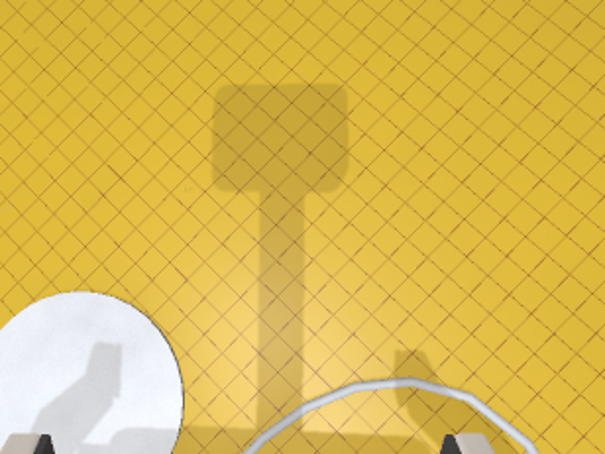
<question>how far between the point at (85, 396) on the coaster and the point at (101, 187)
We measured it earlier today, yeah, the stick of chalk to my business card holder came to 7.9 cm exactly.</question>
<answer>Roughly 9.2 cm.</answer>
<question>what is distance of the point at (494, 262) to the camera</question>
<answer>Roughly 21.7 cm.</answer>
